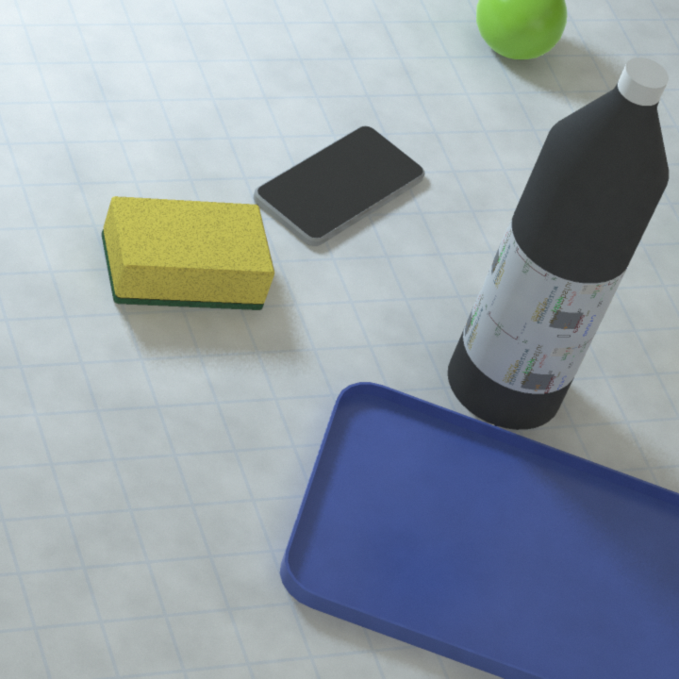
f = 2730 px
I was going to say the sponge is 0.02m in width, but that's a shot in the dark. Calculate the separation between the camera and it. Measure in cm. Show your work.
Physical span ≈ 8.1 cm
Edges: (185, 307), (190, 201)
Apparent span = sqrt((190 - 185)^2 + (307 - 201)^2) = 106 px
Depth = focal length * physical span / apparent span = 2730 * 8.1 / 106 = 208.6 cm
